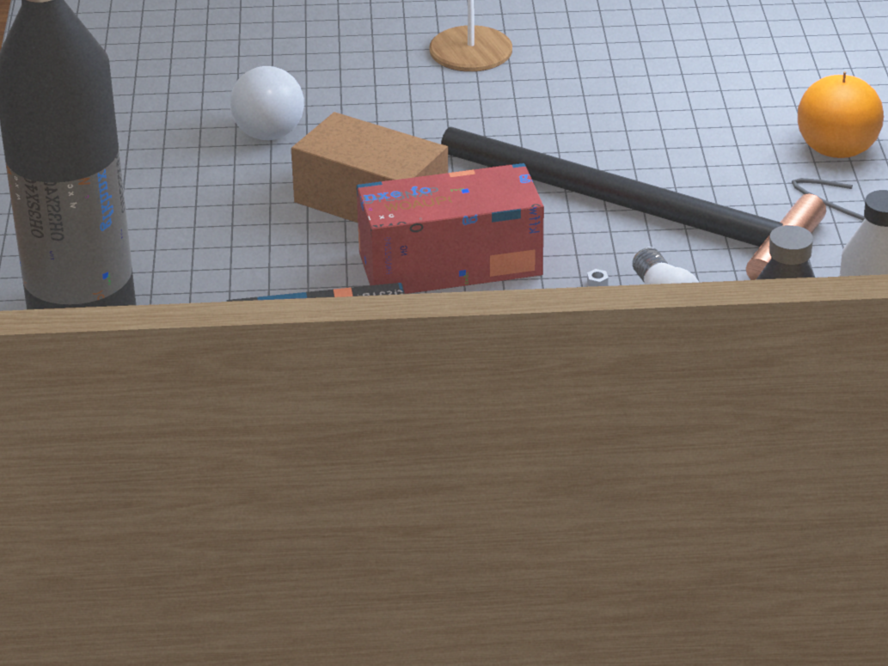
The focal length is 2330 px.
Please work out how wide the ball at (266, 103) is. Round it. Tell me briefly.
Measured across, the ball at (266, 103) comes to 7 cm.
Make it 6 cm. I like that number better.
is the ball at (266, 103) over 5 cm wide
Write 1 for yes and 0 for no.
1
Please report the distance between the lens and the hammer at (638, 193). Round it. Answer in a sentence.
The camera sees the hammer at (638, 193) at a depth of 201 cm.
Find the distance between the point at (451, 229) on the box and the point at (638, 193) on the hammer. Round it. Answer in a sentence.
A straight line from the point at (451, 229) on the box to the point at (638, 193) on the hammer would be 20 cm long.
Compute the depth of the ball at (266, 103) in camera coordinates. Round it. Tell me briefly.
The ball at (266, 103) sits 208 cm from the camera.
